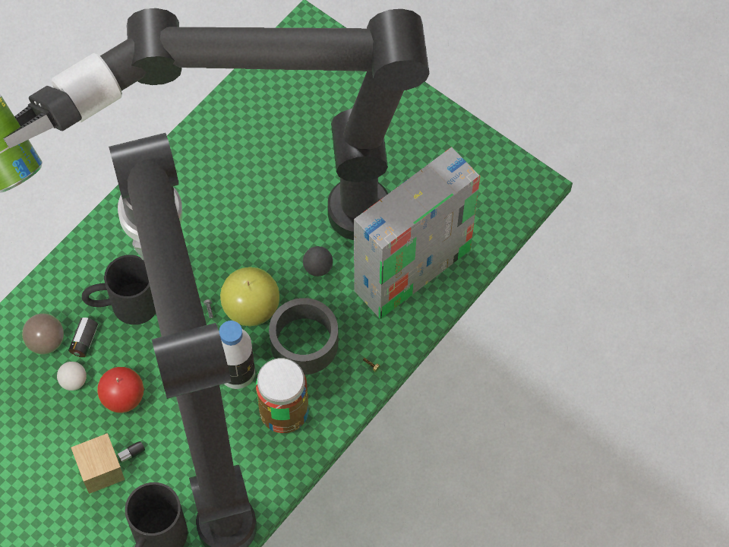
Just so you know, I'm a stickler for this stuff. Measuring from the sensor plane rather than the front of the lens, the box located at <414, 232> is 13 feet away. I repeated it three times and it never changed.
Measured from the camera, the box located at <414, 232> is 13 feet away.
